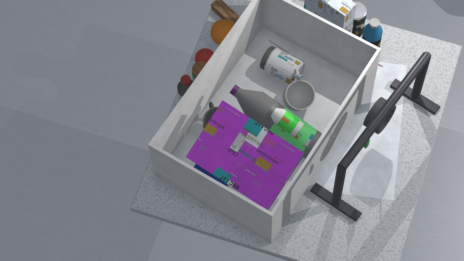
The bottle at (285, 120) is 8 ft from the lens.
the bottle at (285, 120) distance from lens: 8 ft
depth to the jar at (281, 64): 8 ft
